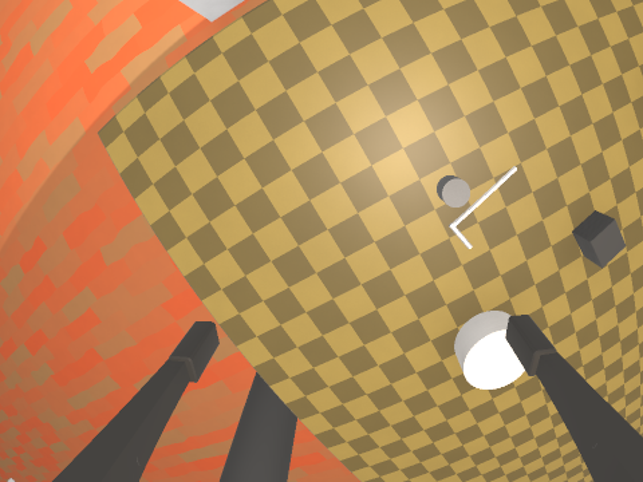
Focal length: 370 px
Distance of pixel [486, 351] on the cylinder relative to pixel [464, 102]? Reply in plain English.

About 146 mm apart.

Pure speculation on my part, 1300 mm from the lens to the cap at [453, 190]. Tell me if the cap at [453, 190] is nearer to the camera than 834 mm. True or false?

True

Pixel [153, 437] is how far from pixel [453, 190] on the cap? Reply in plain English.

About 170 mm.

